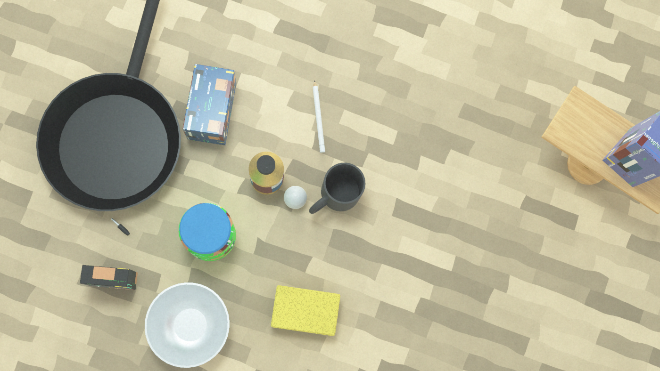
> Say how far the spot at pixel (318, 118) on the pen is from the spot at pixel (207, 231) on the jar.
They're about 0.3m apart.
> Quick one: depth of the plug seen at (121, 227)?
Roughly 1.37m from the viewpoint.
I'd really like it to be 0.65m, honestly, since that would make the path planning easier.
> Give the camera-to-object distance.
Looks like 1.37m.
